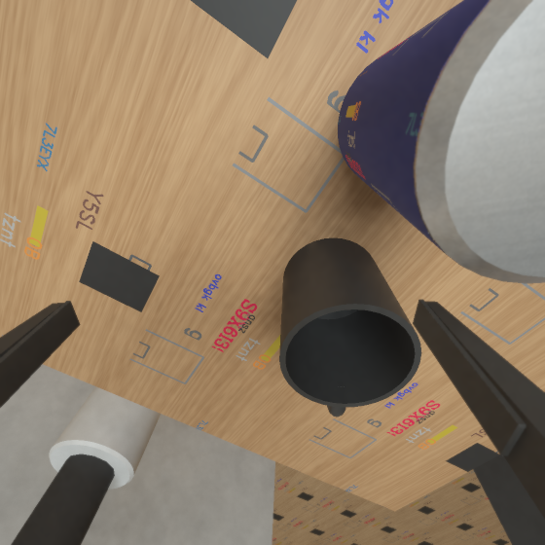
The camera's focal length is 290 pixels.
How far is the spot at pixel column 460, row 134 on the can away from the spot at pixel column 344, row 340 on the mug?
About 161 mm
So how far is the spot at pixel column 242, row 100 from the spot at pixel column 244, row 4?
About 40 mm
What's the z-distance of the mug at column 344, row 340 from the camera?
About 197 mm
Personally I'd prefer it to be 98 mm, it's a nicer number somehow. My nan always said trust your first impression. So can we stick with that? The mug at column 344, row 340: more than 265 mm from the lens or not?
No
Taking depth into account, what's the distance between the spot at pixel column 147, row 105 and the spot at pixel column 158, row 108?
About 6 mm
